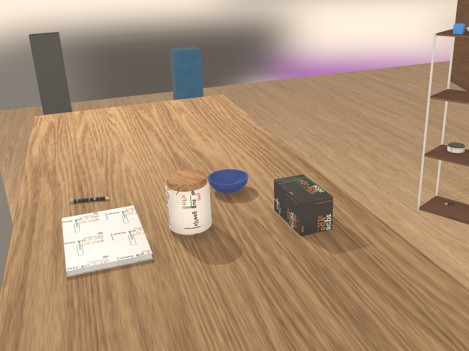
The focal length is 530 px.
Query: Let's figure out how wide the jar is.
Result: 8.5 cm
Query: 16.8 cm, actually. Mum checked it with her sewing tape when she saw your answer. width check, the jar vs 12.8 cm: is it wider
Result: yes
